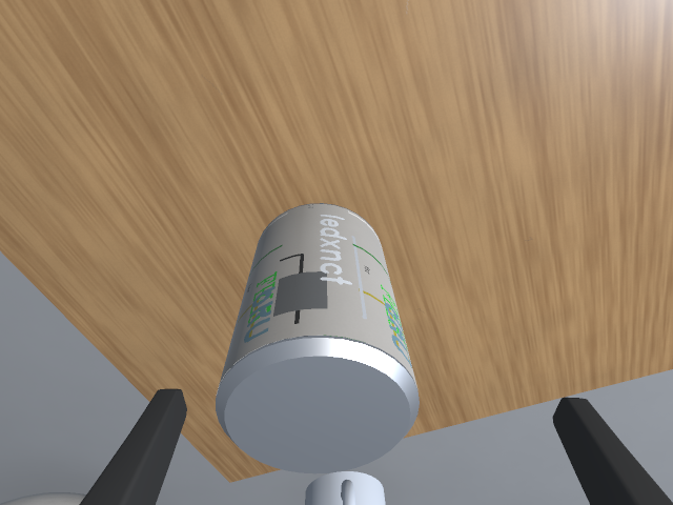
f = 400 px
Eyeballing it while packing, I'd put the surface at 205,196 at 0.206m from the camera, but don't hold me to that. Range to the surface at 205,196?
0.212m
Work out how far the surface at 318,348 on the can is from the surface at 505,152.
0.148m
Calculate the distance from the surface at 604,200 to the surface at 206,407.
0.301m
